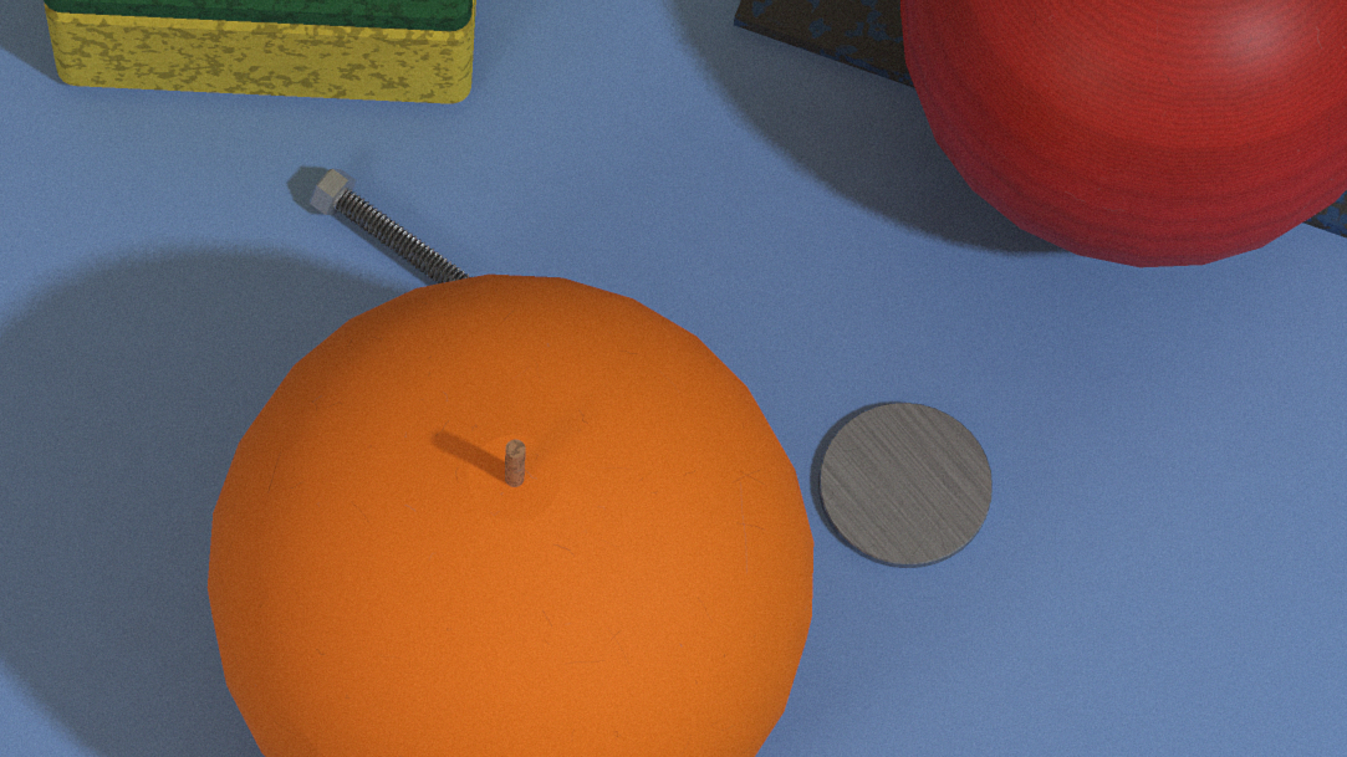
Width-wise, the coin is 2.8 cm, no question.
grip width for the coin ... 2.8 cm
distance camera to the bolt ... 71.3 cm
